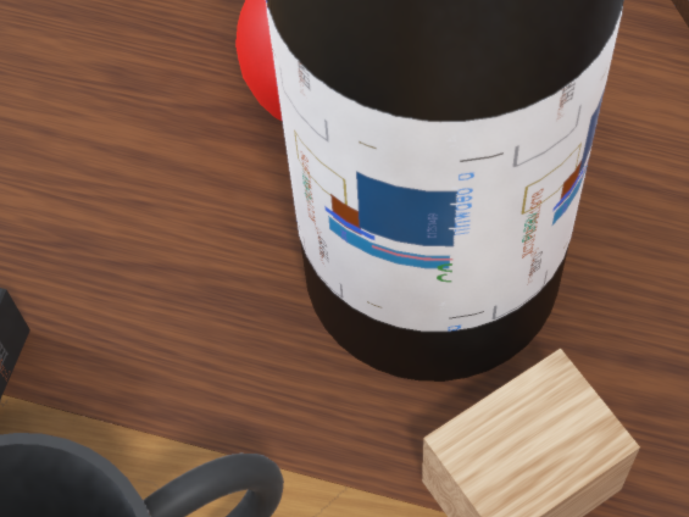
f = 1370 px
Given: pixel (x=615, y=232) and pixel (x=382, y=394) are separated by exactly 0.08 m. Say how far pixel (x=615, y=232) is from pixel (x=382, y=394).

I'll go with the given 0.08 m.

